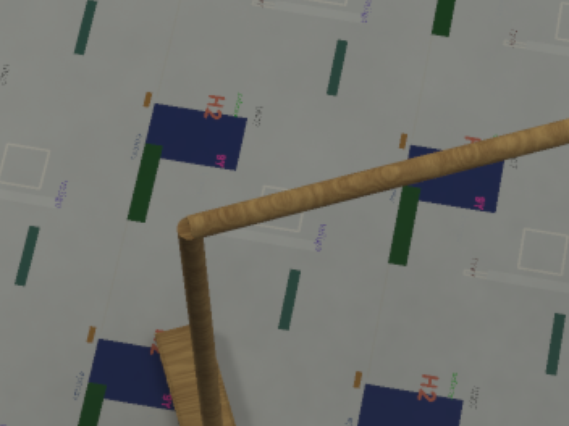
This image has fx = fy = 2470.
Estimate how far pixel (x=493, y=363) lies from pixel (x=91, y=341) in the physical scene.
230mm
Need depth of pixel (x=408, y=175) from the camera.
1111mm
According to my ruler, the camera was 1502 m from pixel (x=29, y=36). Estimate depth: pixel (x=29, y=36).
Roughly 1502mm. The 1502 m figure must have the wrong number or unit.
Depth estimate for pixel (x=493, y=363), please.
1406mm
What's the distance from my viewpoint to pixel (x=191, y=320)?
1191mm
